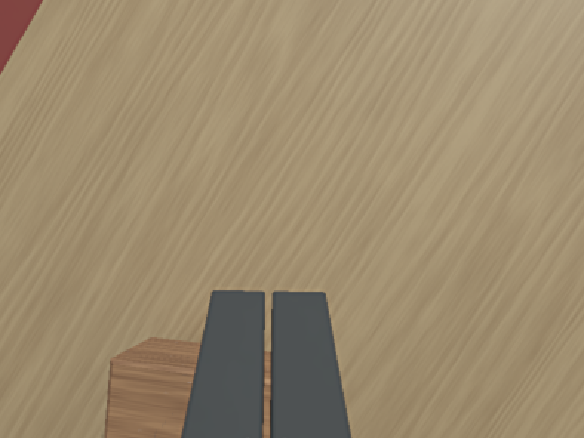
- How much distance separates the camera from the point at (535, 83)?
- Somewhere near 9 in.
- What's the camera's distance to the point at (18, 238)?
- 10.1 in from the camera.
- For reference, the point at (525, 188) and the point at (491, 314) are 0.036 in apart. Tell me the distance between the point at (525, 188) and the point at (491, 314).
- Roughly 1.4 in. The 0.036 in figure must have the wrong number or unit.
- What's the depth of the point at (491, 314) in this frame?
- The point at (491, 314) sits about 9.2 in away.
